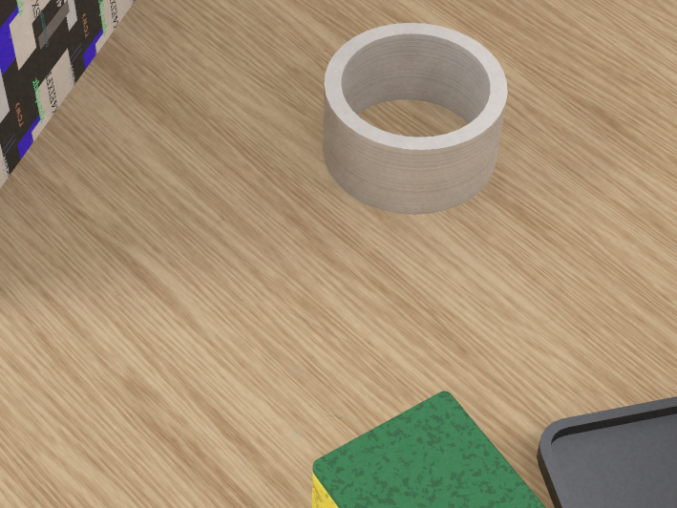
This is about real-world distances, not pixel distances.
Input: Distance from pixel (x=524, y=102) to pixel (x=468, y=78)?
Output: 4.8 cm
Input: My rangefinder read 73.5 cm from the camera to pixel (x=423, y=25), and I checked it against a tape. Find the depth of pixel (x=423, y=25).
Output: 73.5 cm
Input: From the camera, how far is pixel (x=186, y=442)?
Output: 62.3 cm
